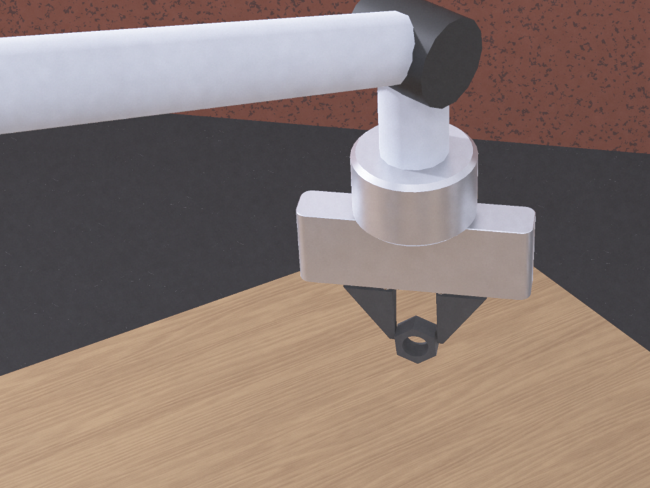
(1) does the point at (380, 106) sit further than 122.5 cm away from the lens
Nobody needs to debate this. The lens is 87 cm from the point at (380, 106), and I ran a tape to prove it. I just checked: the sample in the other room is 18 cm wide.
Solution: no
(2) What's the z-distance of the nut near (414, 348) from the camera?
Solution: 98.7 cm
